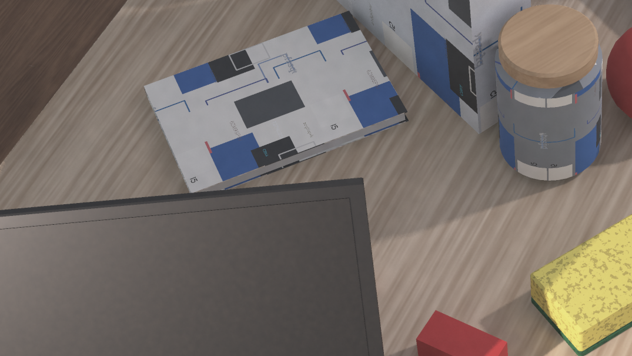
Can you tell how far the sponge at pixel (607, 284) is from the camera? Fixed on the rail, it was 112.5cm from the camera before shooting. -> 112.5cm
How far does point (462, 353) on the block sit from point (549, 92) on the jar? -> 18.8cm
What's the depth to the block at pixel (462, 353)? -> 110.7cm
